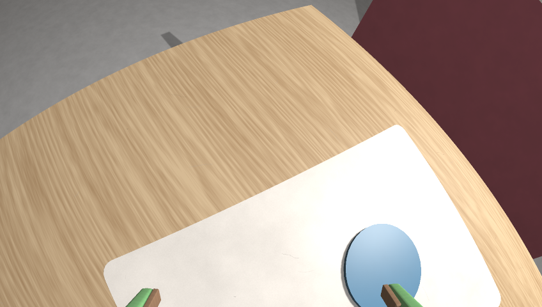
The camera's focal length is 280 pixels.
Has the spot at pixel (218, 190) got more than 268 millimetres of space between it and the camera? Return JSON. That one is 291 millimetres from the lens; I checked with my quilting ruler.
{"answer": true}
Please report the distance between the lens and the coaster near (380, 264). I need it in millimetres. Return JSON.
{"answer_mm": 289}
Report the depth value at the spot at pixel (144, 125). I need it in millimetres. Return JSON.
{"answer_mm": 303}
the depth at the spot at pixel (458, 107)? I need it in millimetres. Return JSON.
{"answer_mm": 684}
